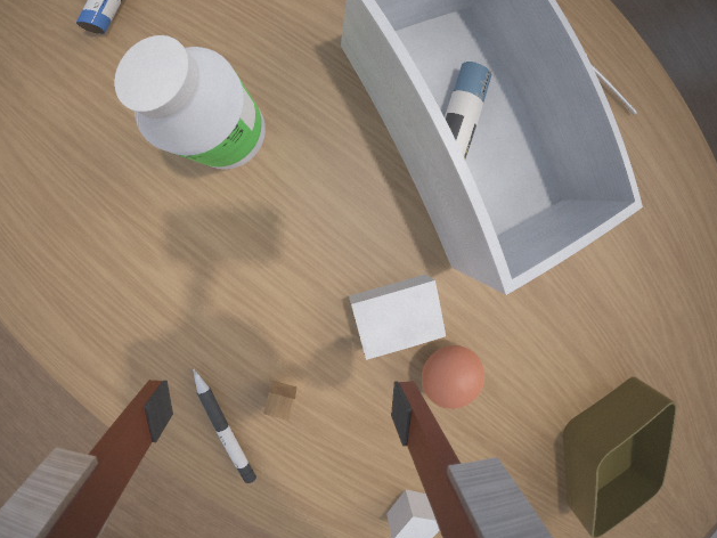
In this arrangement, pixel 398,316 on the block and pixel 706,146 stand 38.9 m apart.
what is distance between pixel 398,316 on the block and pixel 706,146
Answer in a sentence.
I think there's been a mix-up: it looks like 38.9 cm, not 38.9 m.
